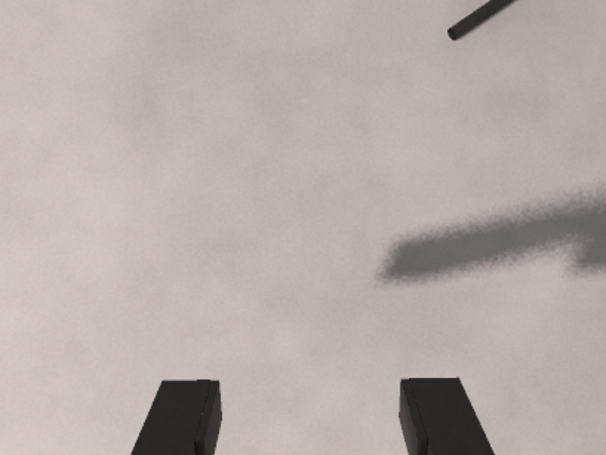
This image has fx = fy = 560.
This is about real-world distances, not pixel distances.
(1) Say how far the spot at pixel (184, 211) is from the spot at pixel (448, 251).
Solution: Approx. 8.9 cm.
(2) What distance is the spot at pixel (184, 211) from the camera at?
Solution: Approx. 18.5 cm.
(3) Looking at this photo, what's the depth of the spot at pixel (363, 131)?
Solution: Approx. 19.2 cm.
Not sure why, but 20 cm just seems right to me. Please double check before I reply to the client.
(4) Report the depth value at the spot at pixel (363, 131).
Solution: Approx. 19.2 cm.
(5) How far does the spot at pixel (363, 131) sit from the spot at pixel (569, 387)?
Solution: Approx. 10.9 cm.
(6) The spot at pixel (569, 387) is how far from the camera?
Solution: Approx. 18.5 cm.
